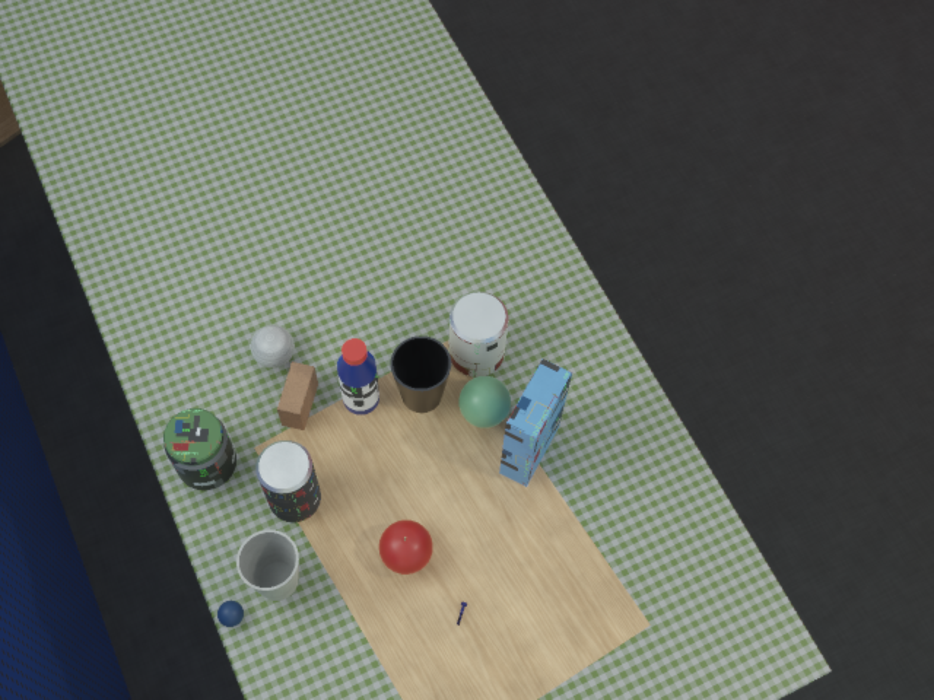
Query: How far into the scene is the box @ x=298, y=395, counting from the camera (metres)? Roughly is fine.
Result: It's 1.5 m away.
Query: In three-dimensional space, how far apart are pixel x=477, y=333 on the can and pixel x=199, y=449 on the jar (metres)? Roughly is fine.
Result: It's about 0.4 m.
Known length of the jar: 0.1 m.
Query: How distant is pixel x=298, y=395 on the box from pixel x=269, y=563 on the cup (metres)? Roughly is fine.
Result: 0.2 m
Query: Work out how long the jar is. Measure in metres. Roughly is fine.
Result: 0.1 m end to end.
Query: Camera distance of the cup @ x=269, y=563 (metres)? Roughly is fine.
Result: That's 1.3 m.
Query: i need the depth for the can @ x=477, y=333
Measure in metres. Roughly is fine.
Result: Depth: 1.4 m.
